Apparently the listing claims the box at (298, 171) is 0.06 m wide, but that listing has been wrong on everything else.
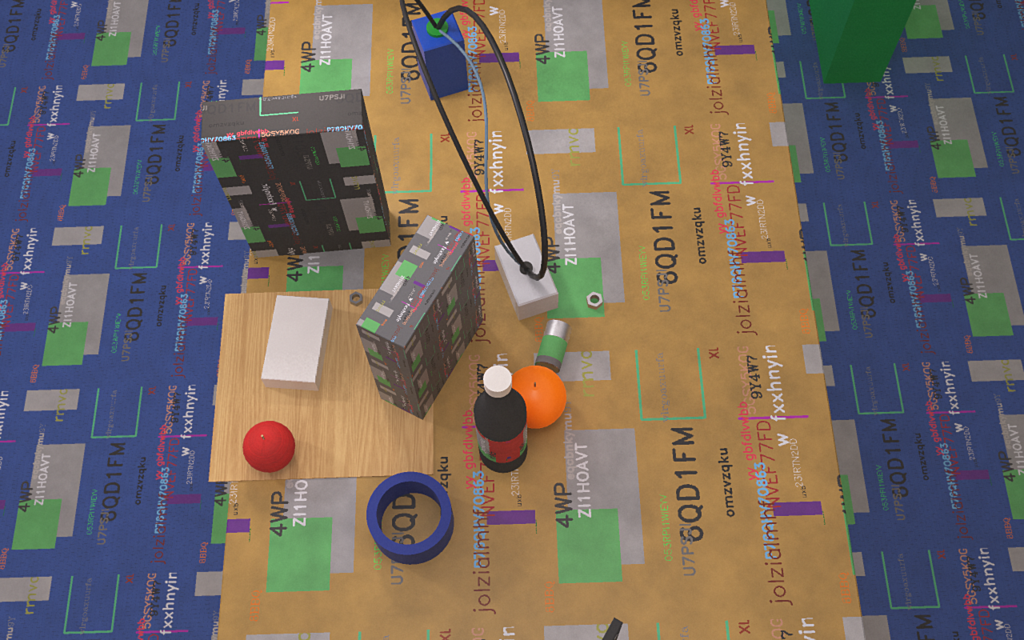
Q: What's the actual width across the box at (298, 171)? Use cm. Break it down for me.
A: Distance from the camera ~ 136.5 cm
Edges: (219, 180), (379, 166)
Span in pixels = sqrt((379 - 219)**2 + (180 - 166)**2) = 161 px
Focal length ~ 1140 px
Physical span = distance from the camera * span in pixels / focal length = 136.5 * 161 / 1140 = 19.3 cm
